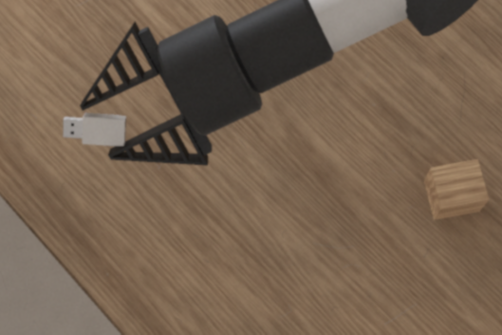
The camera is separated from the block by 67 centimeters.
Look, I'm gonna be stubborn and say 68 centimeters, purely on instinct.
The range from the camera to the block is 67 centimeters.
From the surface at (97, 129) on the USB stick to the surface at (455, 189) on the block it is 25 centimeters.
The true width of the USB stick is 2 centimeters.
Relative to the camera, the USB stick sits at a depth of 59 centimeters.
